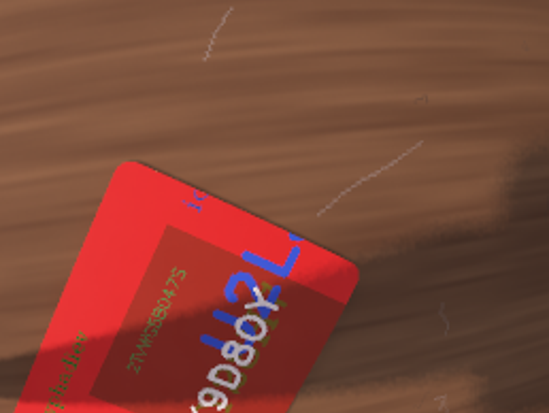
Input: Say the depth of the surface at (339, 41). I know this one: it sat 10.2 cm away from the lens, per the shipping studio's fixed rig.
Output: 10.2 cm, going by the figure you gave.
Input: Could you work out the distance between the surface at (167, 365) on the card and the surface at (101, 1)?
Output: 7.4 cm
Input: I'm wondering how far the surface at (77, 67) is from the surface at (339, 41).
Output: 5.2 cm
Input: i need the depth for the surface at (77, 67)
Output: 9.1 cm.
